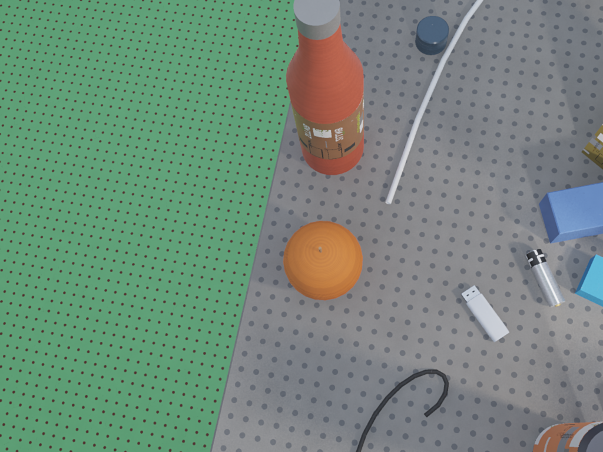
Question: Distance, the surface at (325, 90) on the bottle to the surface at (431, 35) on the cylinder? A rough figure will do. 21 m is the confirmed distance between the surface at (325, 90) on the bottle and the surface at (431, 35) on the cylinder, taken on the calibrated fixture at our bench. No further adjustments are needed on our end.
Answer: It looks closer to 21 cm, so I'd double-check that 21 m.

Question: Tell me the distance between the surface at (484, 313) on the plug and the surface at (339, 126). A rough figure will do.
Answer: About 21 cm apart.

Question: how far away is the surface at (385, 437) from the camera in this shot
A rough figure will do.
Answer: 59 cm, roughly.

